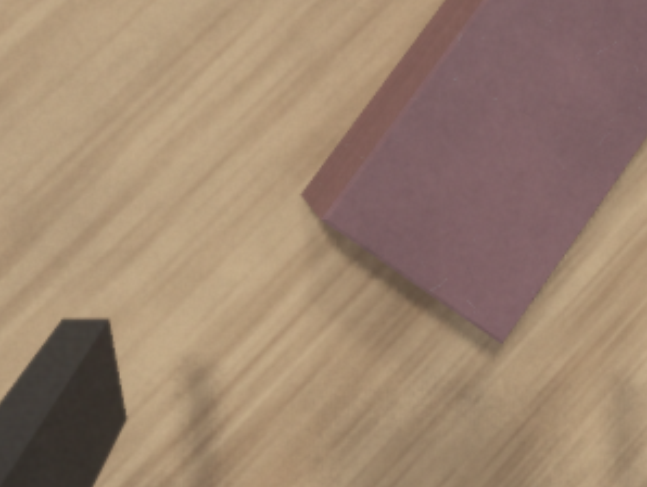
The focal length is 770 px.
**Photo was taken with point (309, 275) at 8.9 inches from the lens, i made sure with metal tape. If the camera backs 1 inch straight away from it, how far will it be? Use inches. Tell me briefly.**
That would be 9.9 inches.

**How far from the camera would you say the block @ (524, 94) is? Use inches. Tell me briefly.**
7.5 inches.

